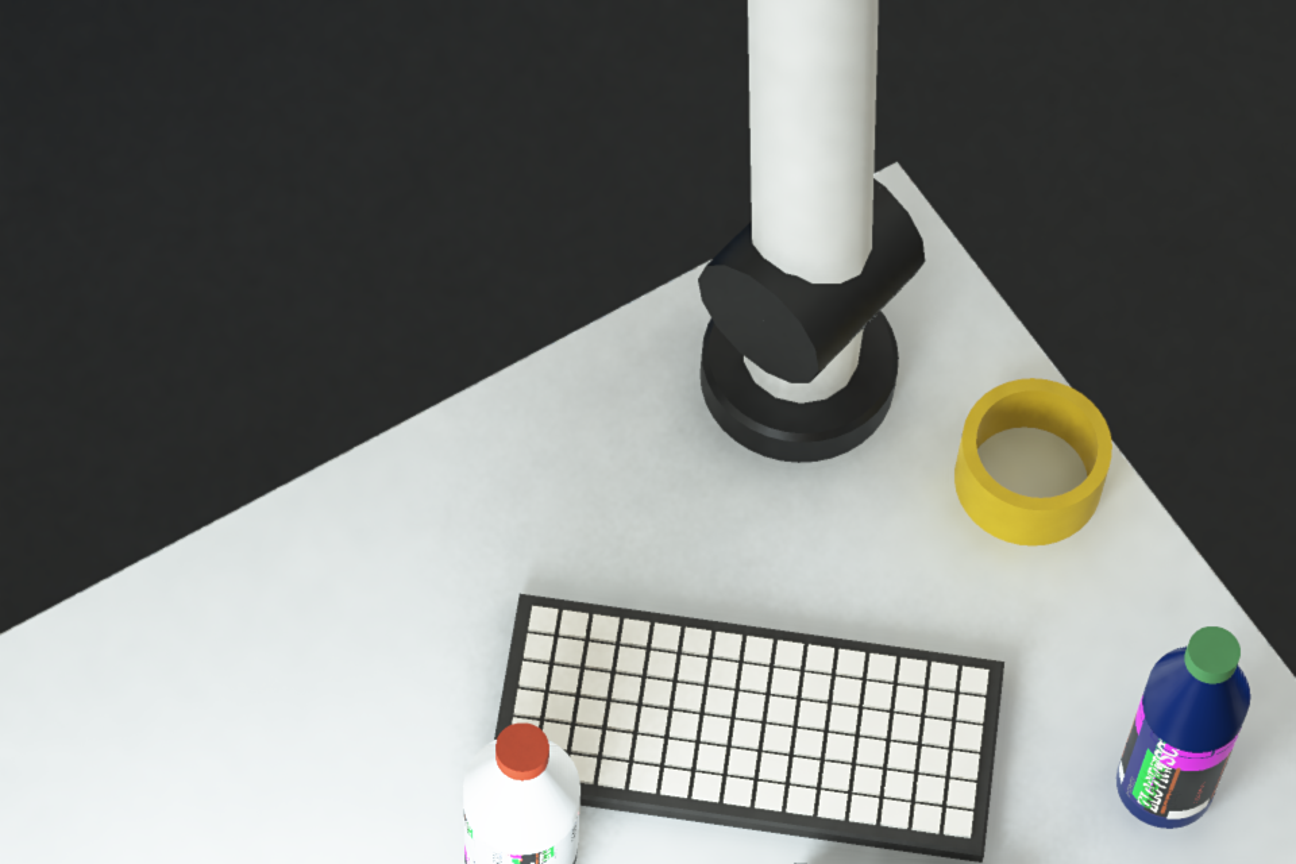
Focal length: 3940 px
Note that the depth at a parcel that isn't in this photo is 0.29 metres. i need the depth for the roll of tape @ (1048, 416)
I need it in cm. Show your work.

Actual span ≈ 9.2 cm
Opposite edges: (961, 444), (1105, 480)
Span in the image = sqrt((1105 - 961)^2 + (480 - 444)^2) = 148 px
Depth = focal length * actual span / span in the image = 3940 * 9.2 / 148 = 244.9 cm
